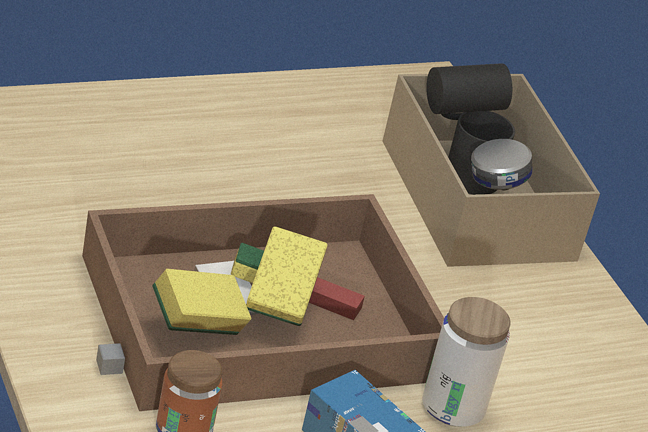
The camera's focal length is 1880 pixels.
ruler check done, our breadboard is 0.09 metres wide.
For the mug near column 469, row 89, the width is 0.07 metres.
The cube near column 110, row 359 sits 2.27 metres from the camera.
